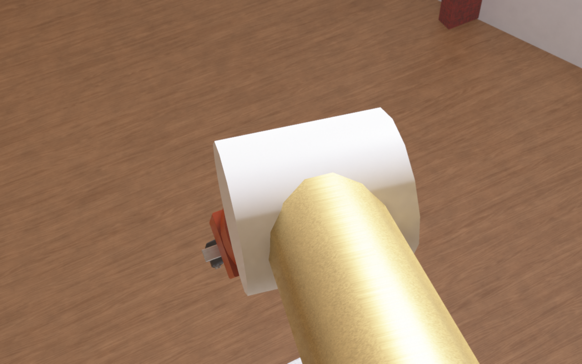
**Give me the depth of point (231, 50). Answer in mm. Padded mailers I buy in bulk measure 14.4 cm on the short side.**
2439

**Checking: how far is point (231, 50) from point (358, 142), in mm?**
2171

